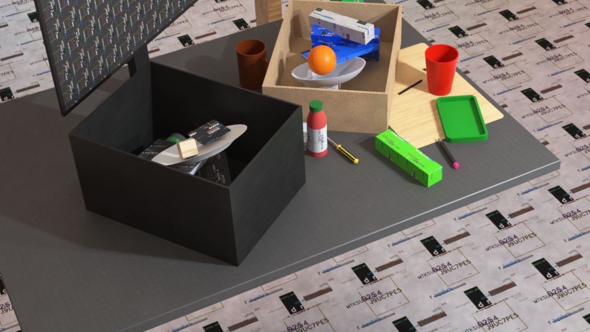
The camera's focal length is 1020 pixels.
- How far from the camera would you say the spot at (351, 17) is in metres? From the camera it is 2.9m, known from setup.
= 2.9
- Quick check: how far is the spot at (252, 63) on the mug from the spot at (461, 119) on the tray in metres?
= 0.58
